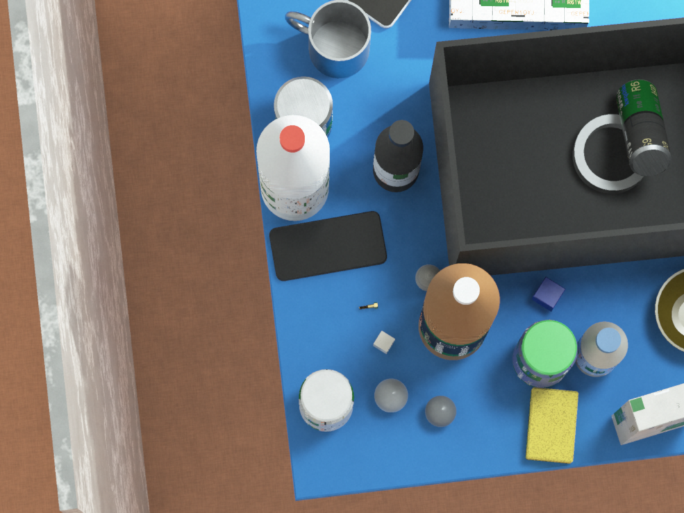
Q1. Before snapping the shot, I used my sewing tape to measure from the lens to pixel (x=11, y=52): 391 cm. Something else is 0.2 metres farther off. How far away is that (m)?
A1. 4.11 metres

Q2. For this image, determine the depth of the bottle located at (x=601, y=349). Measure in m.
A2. 2.85 metres

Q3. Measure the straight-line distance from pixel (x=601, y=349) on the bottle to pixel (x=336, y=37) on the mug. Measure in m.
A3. 0.51 metres

